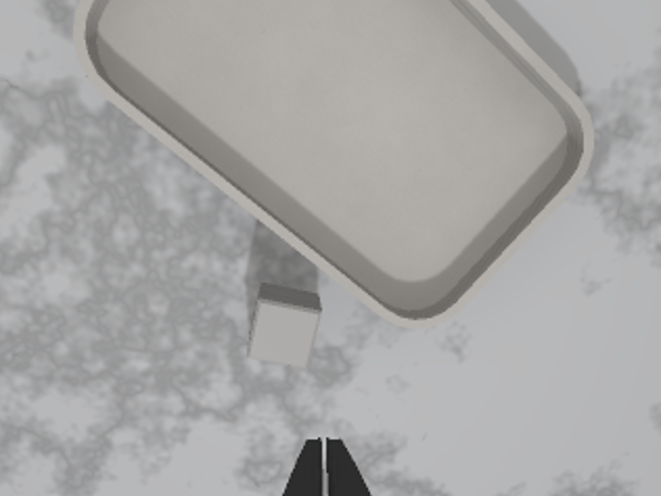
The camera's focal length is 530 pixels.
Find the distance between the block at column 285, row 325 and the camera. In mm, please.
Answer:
194
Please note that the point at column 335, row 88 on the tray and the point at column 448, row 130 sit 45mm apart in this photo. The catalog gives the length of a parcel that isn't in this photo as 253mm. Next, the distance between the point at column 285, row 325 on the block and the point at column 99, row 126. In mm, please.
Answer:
100
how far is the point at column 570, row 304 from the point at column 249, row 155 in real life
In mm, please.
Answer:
146
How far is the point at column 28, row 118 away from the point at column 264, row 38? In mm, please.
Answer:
91
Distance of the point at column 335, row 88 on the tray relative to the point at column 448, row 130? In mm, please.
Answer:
45
